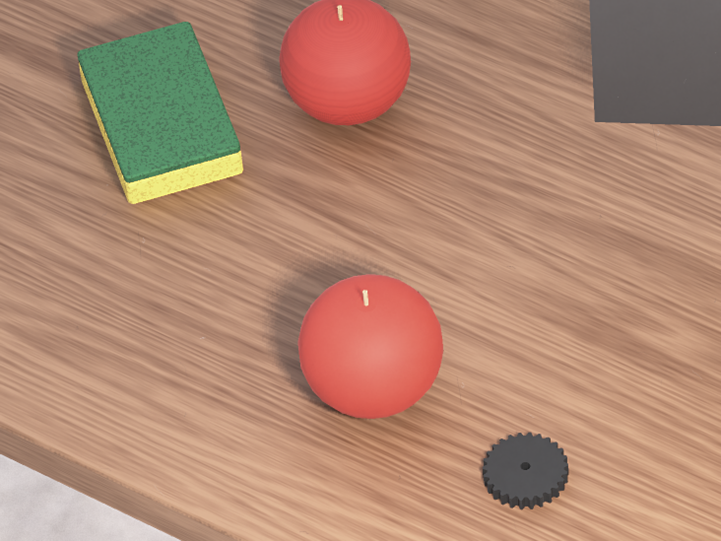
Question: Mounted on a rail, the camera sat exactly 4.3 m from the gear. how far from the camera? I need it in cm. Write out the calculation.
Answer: Depth ≈ 430.0 cm (as stated)
So the depth is 430.0 cm.
